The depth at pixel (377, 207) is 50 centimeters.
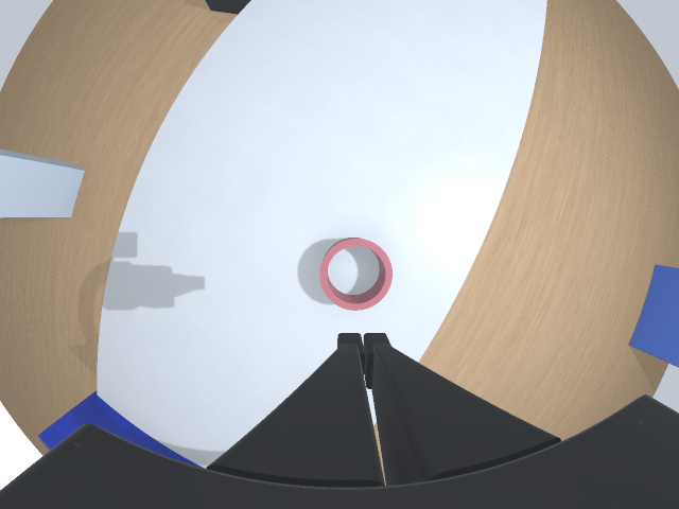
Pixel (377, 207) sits 50 centimeters from the camera.
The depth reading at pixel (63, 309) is 134 centimeters.
